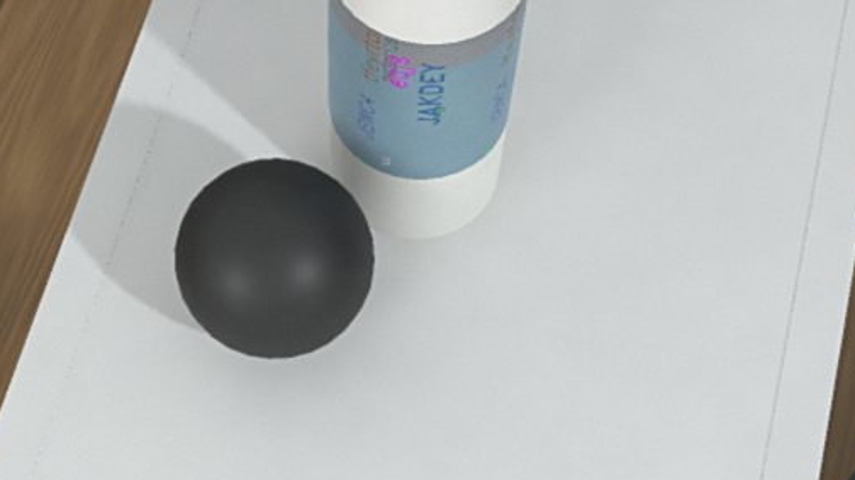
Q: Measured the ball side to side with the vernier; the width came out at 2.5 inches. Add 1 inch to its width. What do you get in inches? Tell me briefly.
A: That comes to 3.5 inches.
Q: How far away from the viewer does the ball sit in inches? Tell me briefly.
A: 21.3 inches from the camera.
